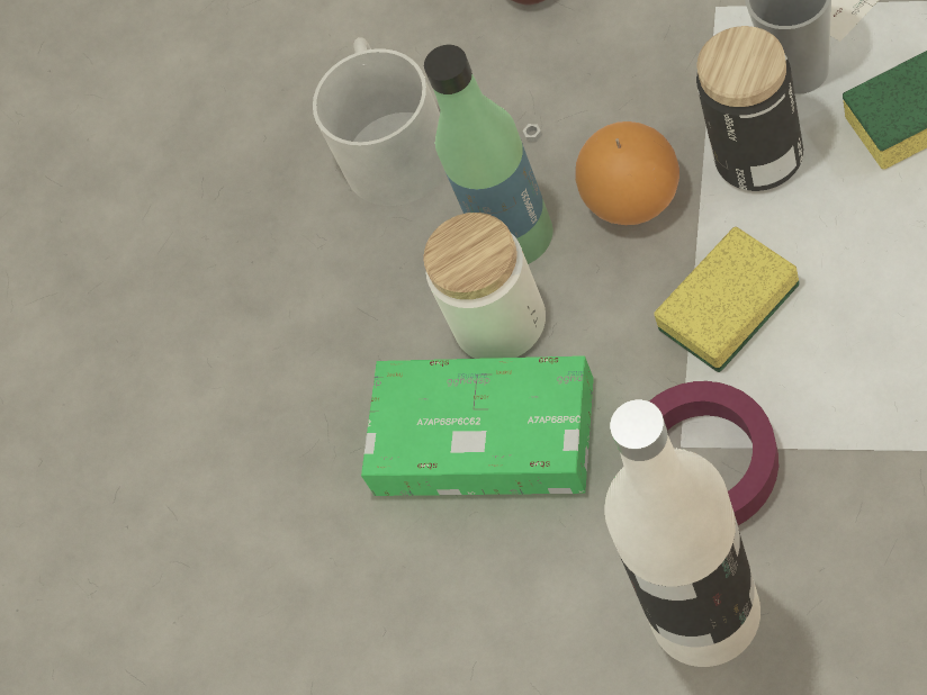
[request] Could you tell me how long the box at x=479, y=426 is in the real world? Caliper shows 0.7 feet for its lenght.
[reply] No need to estimate: it's 0.7 feet.
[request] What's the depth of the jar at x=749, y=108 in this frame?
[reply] That's 6.3 feet.
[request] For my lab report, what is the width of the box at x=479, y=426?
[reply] 0.4 feet wide.
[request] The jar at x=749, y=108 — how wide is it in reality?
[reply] 0.3 feet wide.
